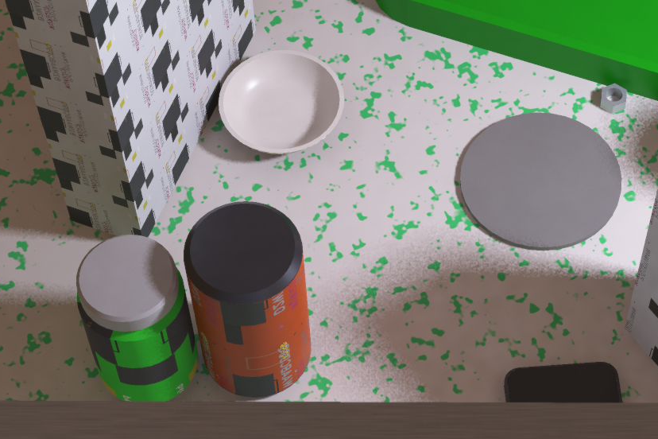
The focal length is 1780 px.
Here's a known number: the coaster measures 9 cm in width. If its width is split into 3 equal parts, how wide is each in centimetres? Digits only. 3
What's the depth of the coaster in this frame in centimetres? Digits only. 100.5
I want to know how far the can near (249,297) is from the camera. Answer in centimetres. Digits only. 85.9
